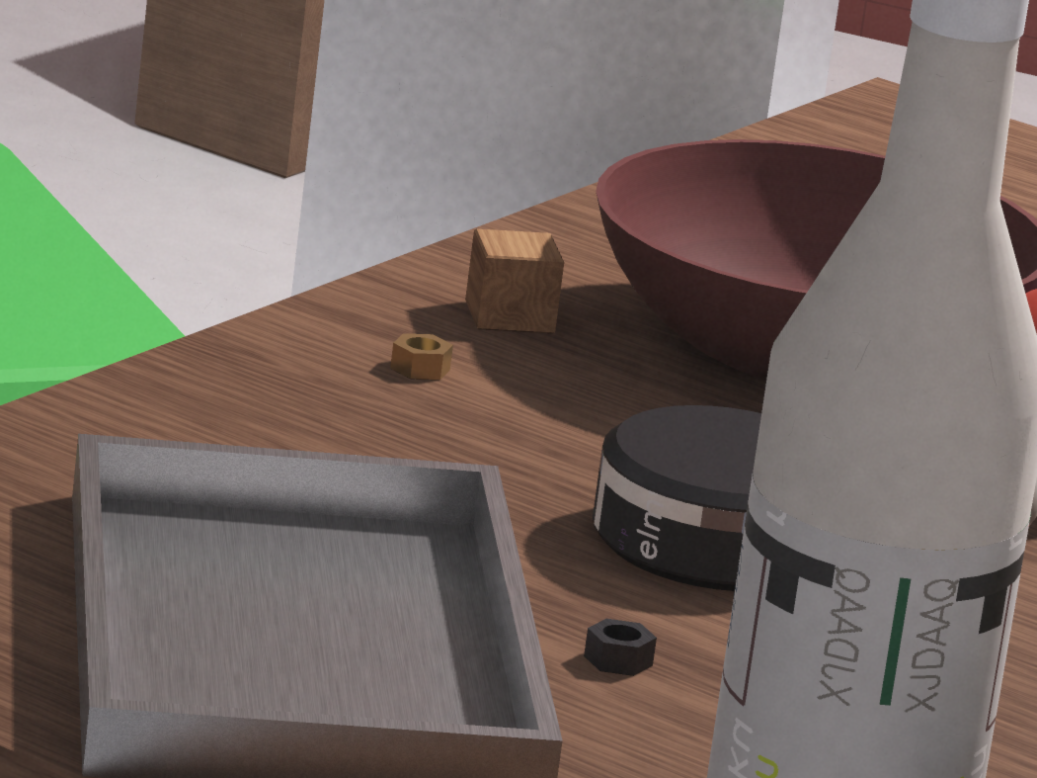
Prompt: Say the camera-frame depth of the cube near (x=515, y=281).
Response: 1.91 meters.

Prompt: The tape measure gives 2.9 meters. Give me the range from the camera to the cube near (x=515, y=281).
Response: The camera is 2.9 meters from the cube near (x=515, y=281).

